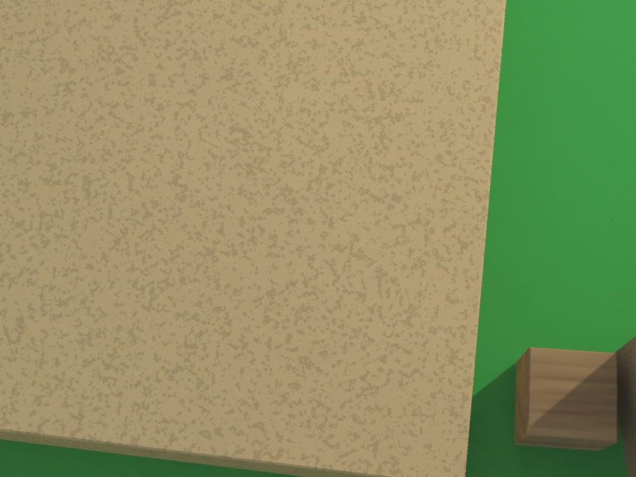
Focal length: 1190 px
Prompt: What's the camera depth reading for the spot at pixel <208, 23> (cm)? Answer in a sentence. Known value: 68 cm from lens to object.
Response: It's 68 cm away.

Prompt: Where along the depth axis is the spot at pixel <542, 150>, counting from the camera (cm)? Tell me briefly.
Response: Depth: 71.8 cm.

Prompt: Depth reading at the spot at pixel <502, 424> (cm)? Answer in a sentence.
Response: That's 67.4 cm.

